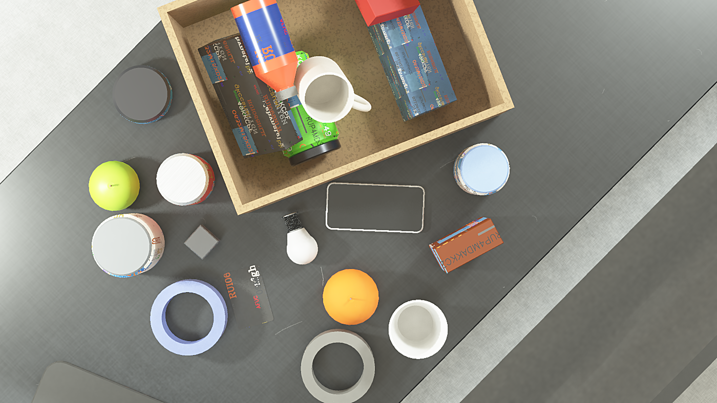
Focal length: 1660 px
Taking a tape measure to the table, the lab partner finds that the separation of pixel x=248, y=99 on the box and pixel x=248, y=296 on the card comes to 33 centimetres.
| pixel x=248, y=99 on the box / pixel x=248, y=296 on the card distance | 33 centimetres |
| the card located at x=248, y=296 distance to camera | 267 centimetres |
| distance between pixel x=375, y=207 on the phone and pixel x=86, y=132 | 48 centimetres |
